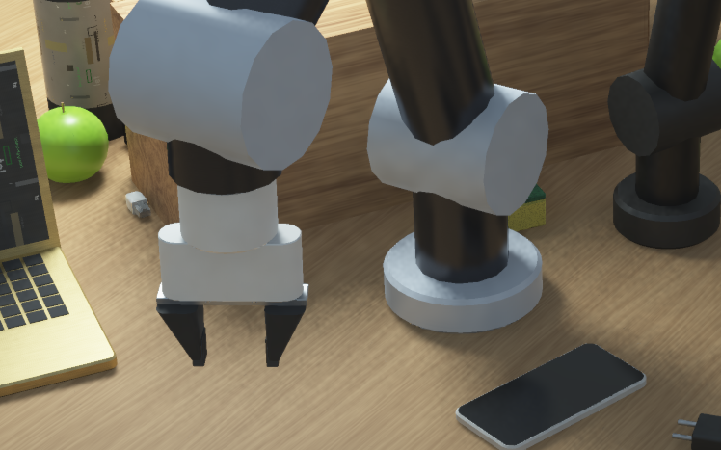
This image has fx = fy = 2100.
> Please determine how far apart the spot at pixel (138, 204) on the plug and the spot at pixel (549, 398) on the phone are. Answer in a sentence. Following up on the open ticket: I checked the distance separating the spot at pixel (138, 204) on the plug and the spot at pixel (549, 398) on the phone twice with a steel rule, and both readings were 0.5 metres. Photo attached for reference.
In the real scene, the spot at pixel (138, 204) on the plug and the spot at pixel (549, 398) on the phone are separated by 0.5 metres, point to point.
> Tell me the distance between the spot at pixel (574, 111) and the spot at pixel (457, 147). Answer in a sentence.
Going straight from the spot at pixel (574, 111) to the spot at pixel (457, 147) covers 0.34 metres.
